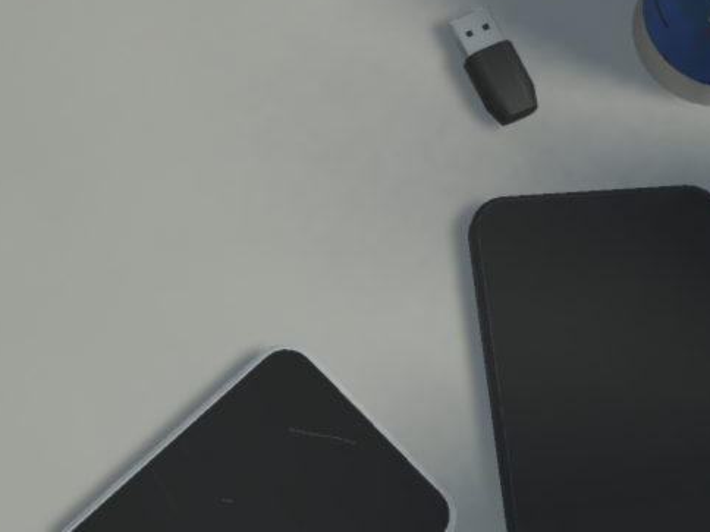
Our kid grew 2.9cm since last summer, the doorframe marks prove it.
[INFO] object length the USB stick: 3.4cm
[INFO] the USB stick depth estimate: 112.8cm
